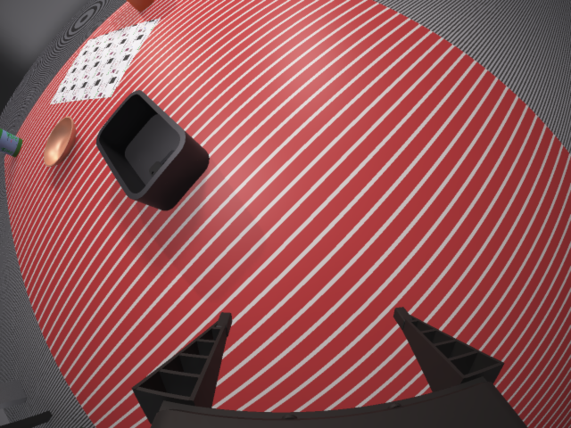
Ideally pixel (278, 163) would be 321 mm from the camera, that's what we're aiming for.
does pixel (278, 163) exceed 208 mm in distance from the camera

Yep.

